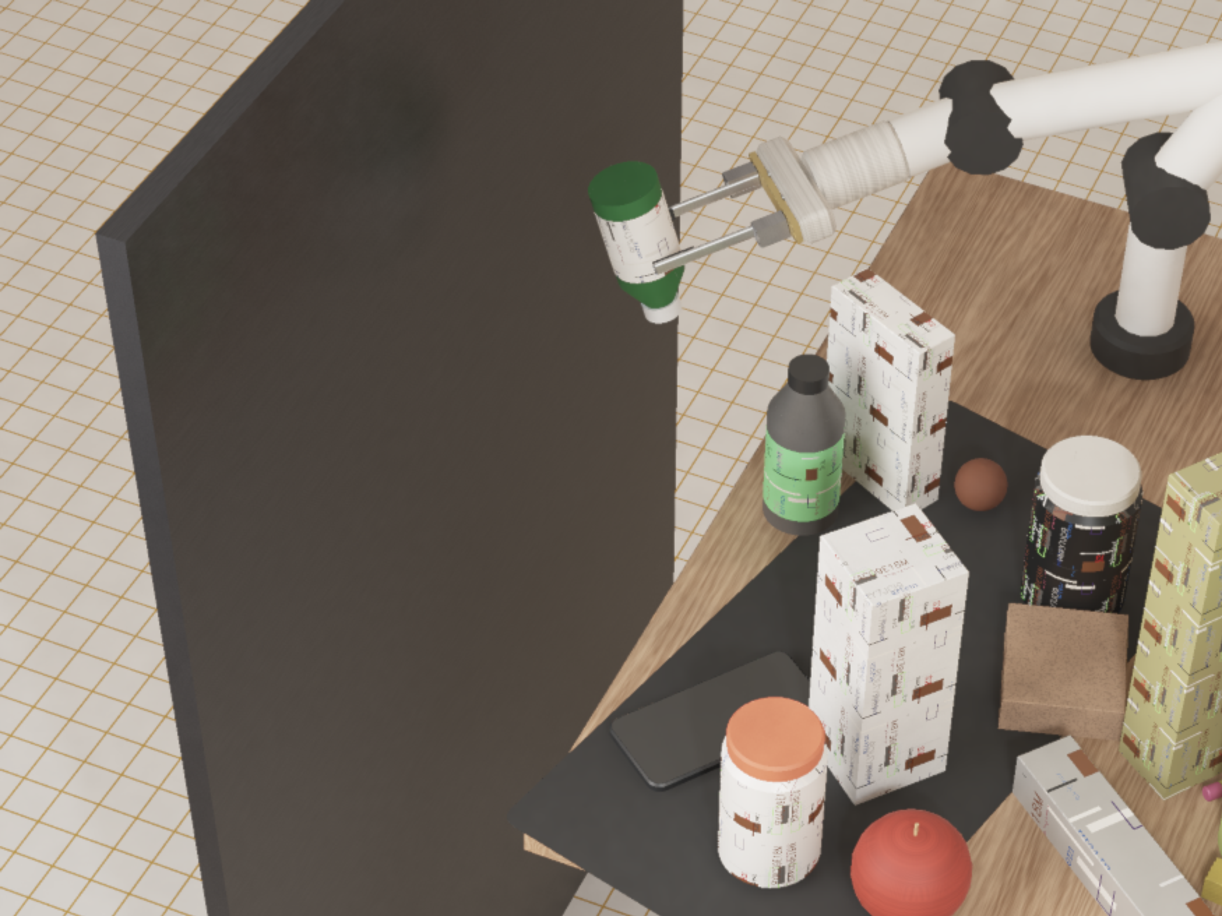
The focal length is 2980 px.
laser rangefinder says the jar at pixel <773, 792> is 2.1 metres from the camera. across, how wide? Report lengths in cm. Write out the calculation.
Depth = 210.0 cm (your figure)
Edge pixels: (720, 788), (823, 796)
Span in pixels = sqrt((823 - 720)^2 + (796 - 788)^2) = 103 px
True span = depth * span in pixels / focal length = 210.0 * 103 / 2980 = 7.3 cm
